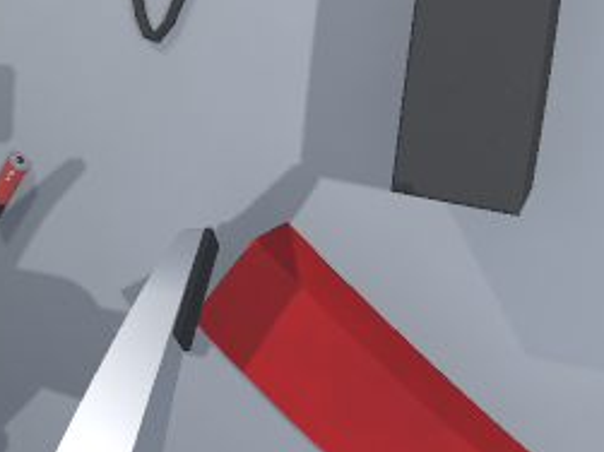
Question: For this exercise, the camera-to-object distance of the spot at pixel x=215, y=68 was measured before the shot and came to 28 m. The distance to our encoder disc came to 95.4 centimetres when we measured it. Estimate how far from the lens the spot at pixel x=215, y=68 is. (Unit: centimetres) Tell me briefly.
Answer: That 28 m doesn't fit this picture. I'd estimate 27.8 centimetres.

